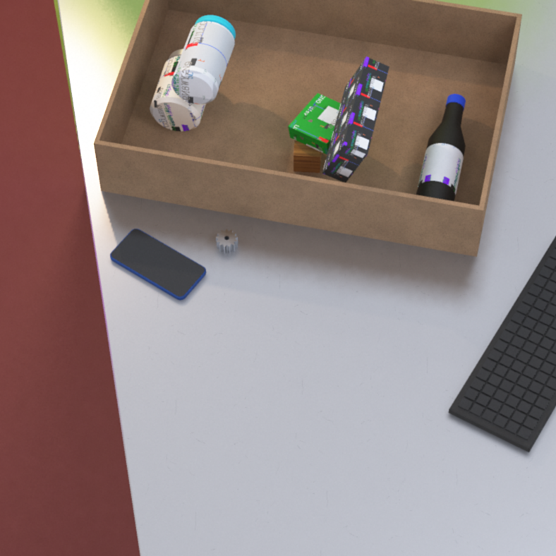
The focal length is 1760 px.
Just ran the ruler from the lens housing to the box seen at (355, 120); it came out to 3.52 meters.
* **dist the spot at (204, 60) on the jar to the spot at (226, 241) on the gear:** 0.38 meters
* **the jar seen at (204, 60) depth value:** 3.64 meters
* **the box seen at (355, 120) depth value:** 3.52 meters
